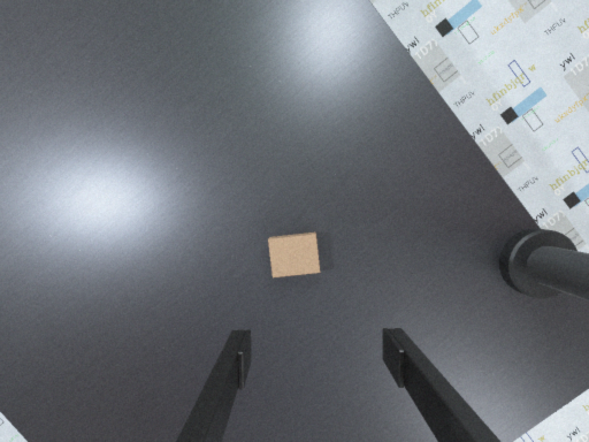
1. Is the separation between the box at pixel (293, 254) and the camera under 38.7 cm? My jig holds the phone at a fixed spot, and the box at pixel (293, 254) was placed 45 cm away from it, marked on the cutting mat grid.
No.
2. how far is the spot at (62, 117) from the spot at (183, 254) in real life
Straight line: 30.6 cm.
